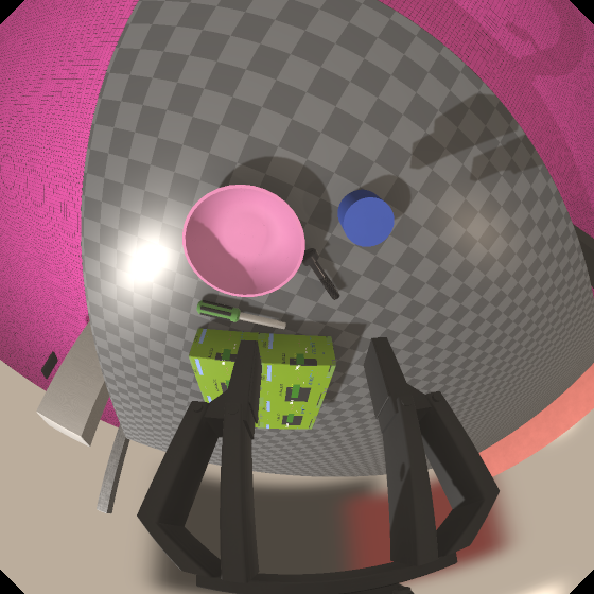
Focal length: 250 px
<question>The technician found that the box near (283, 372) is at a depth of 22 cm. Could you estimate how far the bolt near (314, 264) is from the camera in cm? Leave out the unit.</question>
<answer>18.3</answer>
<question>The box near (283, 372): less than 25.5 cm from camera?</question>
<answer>Yes.</answer>
